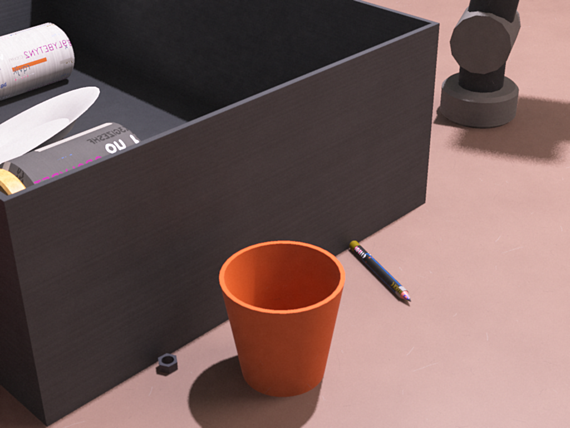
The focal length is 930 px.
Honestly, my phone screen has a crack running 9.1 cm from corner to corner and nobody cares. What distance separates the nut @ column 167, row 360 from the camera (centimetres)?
65.8 centimetres
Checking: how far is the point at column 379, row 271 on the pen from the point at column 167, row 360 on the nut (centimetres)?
18.9 centimetres
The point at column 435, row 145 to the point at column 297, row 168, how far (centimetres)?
29 centimetres
